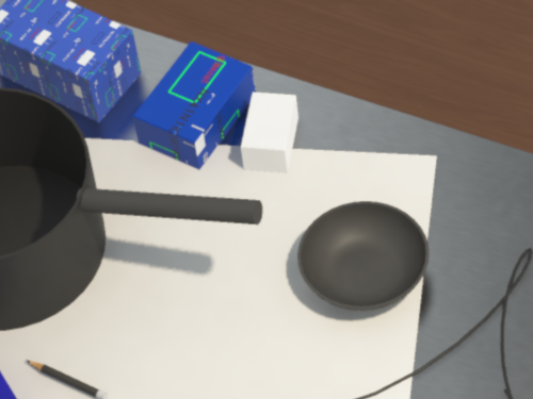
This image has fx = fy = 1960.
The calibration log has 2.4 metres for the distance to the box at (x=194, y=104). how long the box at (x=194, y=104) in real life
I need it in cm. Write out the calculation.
Distance: about 240.0 cm (your figure)
Edges: (159, 151), (229, 57)
Apparent span = sqrt((229 - 159)^2 + (151 - 57)^2) = 117 px
Real span = distance * apparent span / focal length = 240.0 * 117 / 1960 = 14.3 cm
